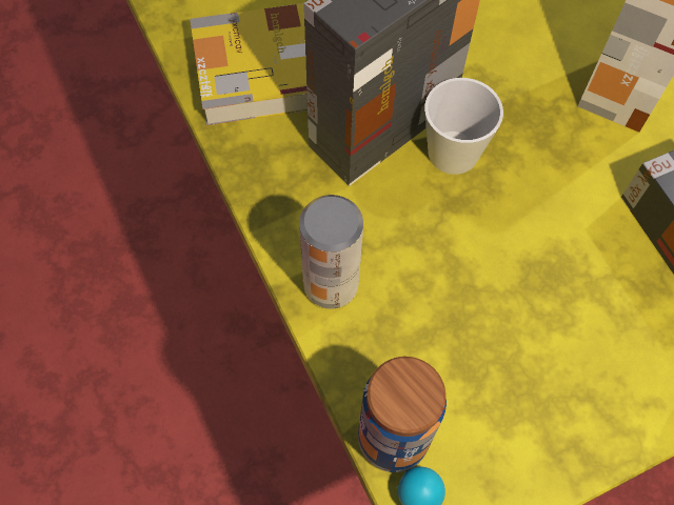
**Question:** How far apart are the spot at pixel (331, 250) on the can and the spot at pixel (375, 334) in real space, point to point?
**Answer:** 14 cm

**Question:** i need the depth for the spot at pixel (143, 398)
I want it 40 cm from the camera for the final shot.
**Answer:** 152 cm

